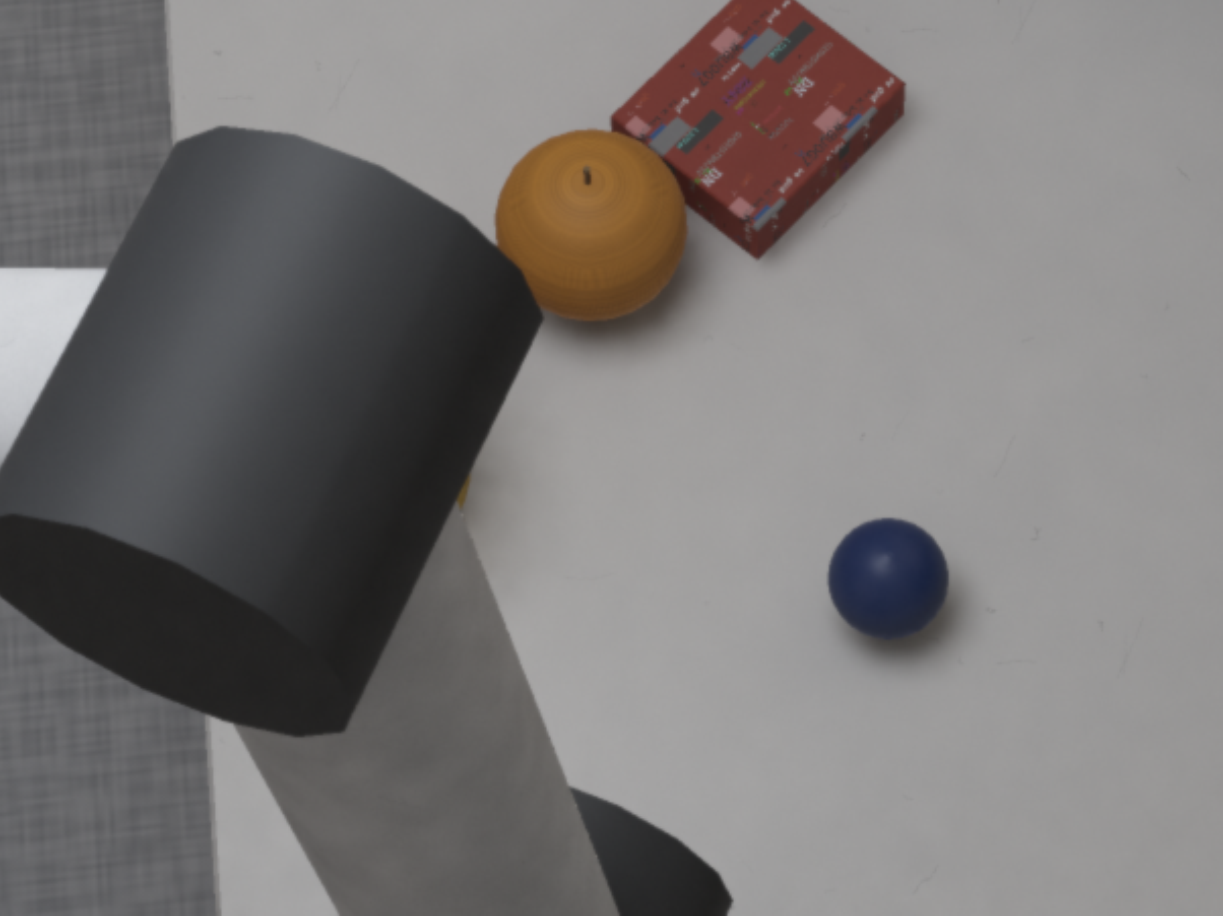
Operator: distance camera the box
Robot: 1.53 meters.
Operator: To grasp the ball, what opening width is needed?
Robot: About 0.04 meters.
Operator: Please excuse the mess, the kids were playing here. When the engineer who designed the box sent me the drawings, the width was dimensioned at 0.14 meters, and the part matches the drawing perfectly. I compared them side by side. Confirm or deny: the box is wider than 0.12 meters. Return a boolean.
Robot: True
